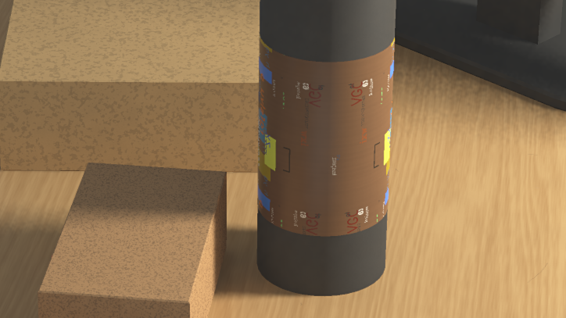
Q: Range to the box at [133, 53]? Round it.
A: Roughly 1.5 m from the viewpoint.
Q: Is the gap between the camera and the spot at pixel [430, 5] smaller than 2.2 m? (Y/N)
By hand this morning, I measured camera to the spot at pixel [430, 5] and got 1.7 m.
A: Y
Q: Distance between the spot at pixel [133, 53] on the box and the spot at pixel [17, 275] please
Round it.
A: It comes to 0.2 m.
